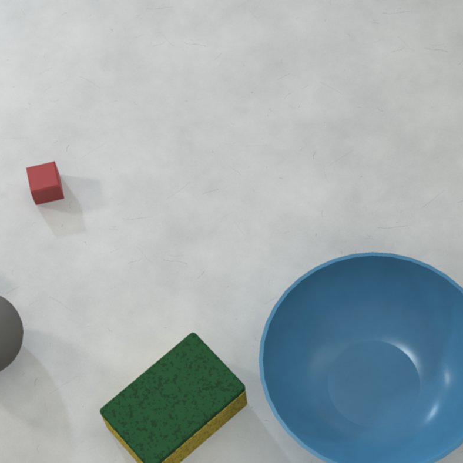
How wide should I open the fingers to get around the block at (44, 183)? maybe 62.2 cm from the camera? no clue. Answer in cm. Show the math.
Depth ≈ 109.9 cm
Edge pixels: (29, 186), (60, 179)
Size in pixels = √((60 − 29)² + (186 − 179)²) = 32 px
Focal length ≈ 1320 px
Real size = depth × size in pixels / focal length = 109.9 × 32 / 1320 = 2.7 cm
